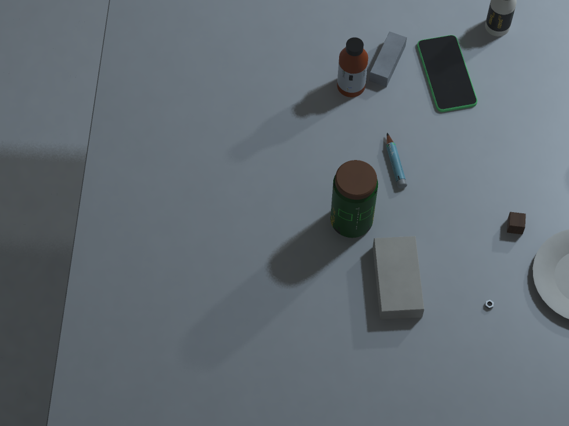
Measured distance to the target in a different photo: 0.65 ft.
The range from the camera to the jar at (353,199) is 7 ft.
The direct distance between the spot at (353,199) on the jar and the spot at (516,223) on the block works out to 1 ft.
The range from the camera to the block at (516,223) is 7 ft.
